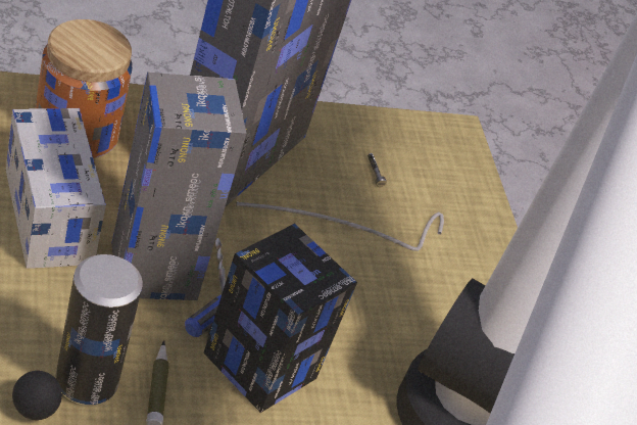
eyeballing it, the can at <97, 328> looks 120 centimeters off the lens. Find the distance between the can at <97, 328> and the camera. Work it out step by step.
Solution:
Physical span: about 5.1 cm
Edges: (64, 324), (130, 335)
Apparent span = sqrt((130 - 64)^2 + (335 - 324)^2) = 67 px
Focal length: about 1270 px
Distance = focal length * physical span / apparent span = 1270 * 5.1 / 67 = 96.7 cm
